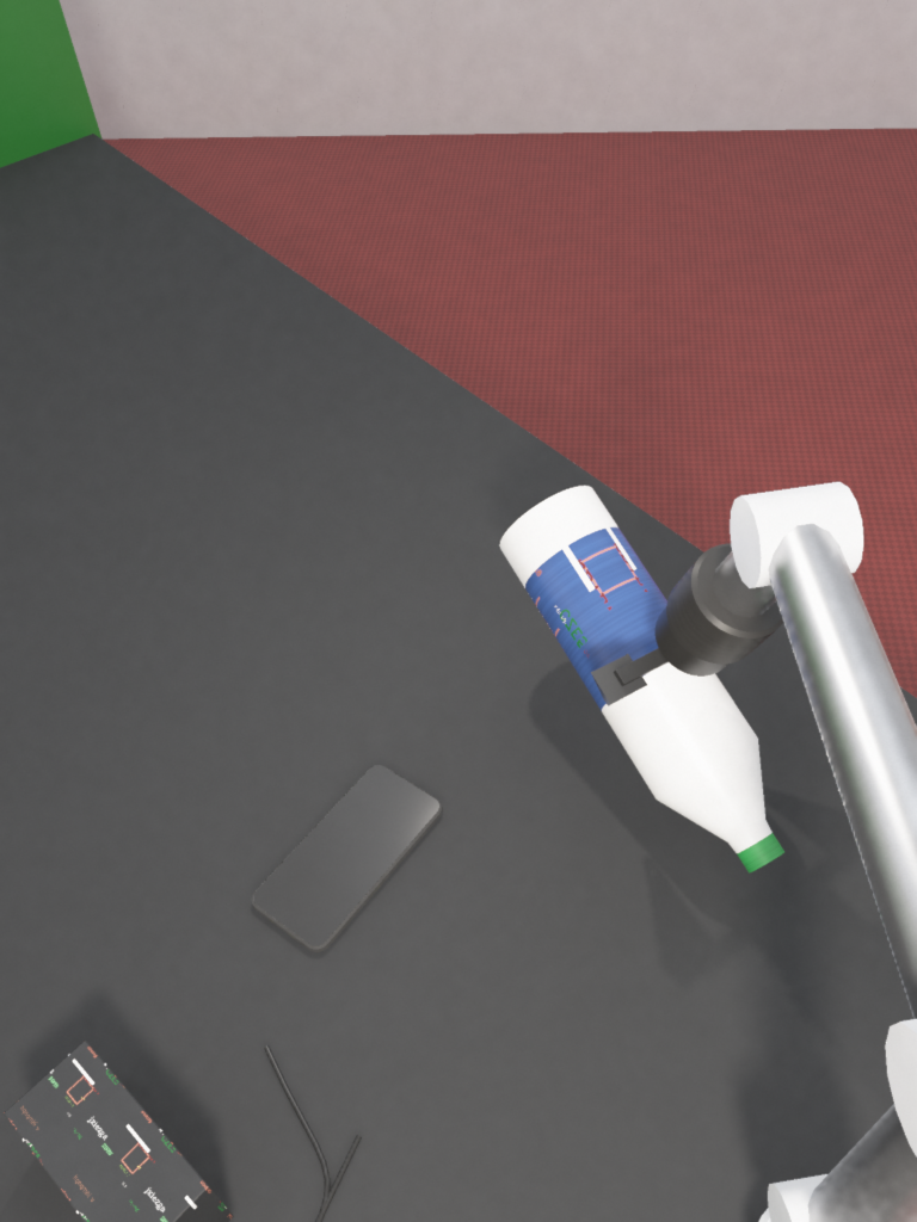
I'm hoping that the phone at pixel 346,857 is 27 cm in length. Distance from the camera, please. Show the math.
Actual size ≈ 15.5 cm
Endpoints: (282, 929), (409, 781)
Size in pixels = √((409 - 282)² + (929 - 781)²) = 195 px
Focal length ≈ 1090 px
Depth = focal length · actual size / size in pixels = 1090 · 15.5 / 195 = 86.6 cm
